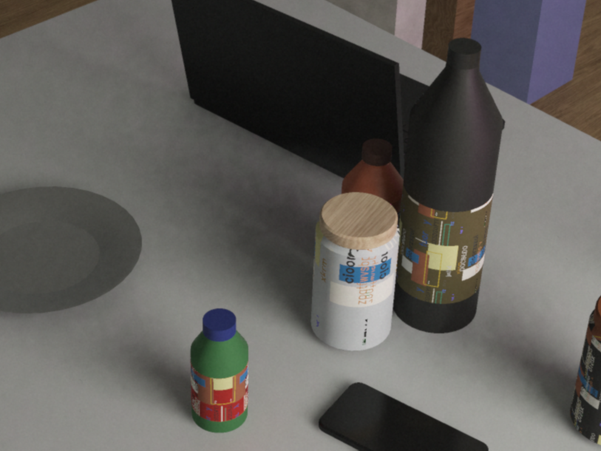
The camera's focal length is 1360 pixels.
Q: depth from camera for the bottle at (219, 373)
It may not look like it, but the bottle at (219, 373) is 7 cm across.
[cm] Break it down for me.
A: Physical size = 7.0 cm (given)
Opposite edges: (191, 370), (248, 370)
Size in pixels = 248 - 191 = 57 px
Depth = focal length × physical size / size in pixels = 1360 × 7.0 / 57 = 167.0 cm
